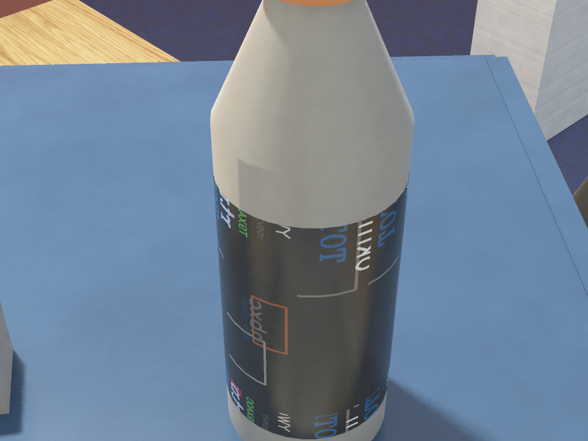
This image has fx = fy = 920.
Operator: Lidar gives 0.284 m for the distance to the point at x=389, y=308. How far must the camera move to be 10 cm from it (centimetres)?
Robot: 18.4 cm
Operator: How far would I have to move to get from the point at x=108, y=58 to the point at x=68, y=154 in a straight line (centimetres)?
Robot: around 77.1 cm
